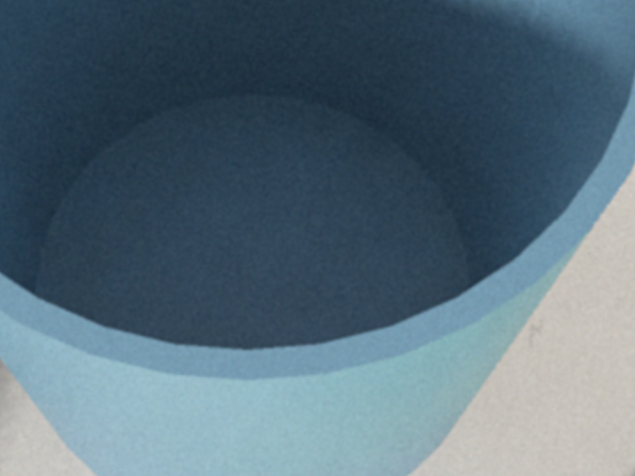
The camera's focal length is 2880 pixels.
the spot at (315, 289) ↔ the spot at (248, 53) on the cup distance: 3 centimeters.
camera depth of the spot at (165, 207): 35.6 centimeters.
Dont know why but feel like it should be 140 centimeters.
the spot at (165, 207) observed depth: 35.6 centimeters.
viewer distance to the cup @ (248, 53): 35.6 centimeters.
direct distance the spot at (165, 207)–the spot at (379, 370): 9 centimeters.
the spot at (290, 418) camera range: 28.4 centimeters.
